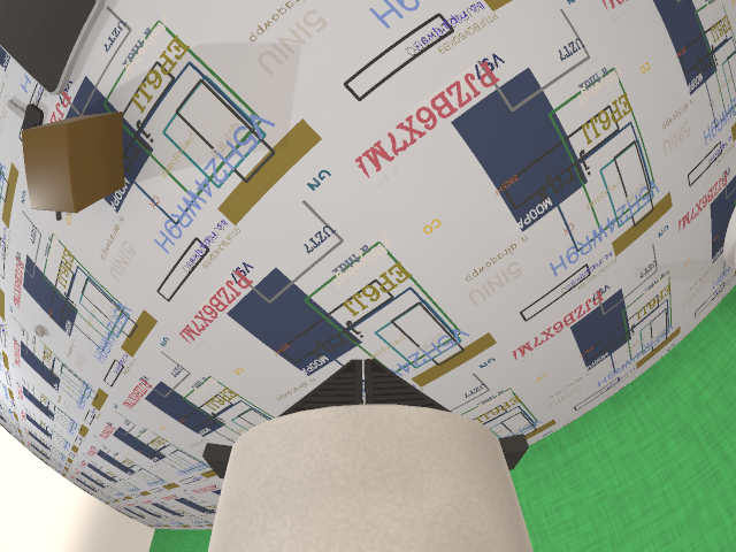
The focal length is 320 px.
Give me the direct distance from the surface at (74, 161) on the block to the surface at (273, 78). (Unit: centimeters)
10.7 centimeters
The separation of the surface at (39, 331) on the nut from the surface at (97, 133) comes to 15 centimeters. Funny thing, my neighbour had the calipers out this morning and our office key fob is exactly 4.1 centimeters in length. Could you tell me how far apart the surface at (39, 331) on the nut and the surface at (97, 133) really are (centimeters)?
15 centimeters
